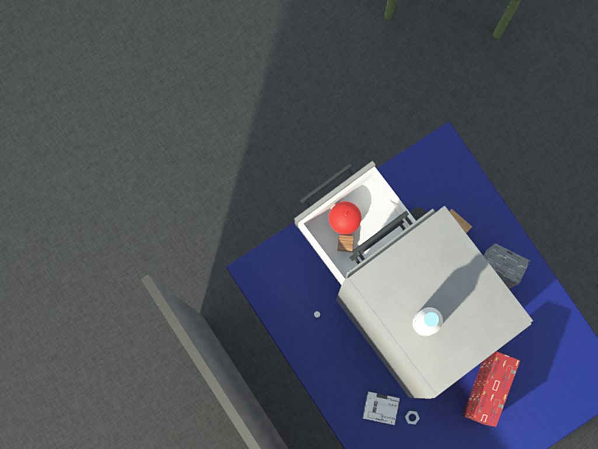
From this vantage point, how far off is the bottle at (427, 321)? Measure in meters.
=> 2.58 m
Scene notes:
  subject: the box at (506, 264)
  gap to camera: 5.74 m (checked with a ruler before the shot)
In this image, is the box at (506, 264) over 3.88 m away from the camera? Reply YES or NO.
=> YES
